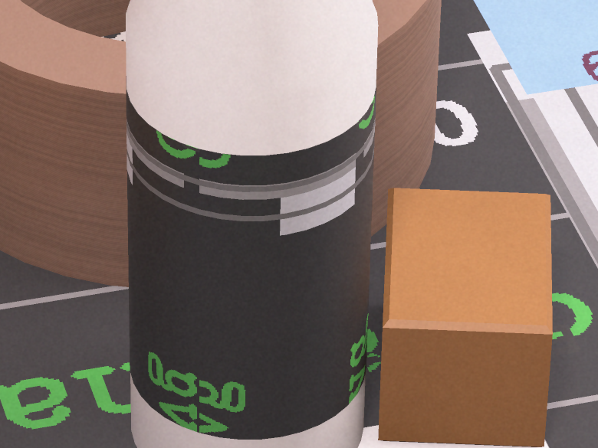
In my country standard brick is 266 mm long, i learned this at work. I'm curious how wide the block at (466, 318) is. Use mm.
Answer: 32 mm
